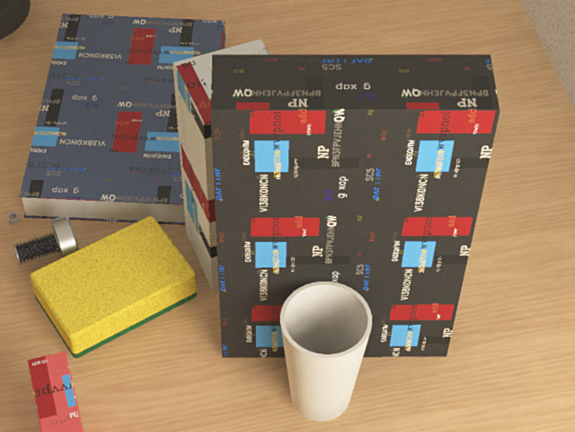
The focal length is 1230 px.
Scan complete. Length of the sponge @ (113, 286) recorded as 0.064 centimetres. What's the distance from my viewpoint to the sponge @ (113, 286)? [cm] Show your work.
0.064 centimetres can't be right, so I'll go by the picture.
Actual span ≈ 11.8 cm
Edge pixels: (49, 318), (179, 251)
Span in pixels = √((179 − 49)² + (318 − 251)²) = 146 px
Distance from the camera = focal length × actual span ÷ span in pixels = 1230 × 11.8 ÷ 146 = 99.4 cm
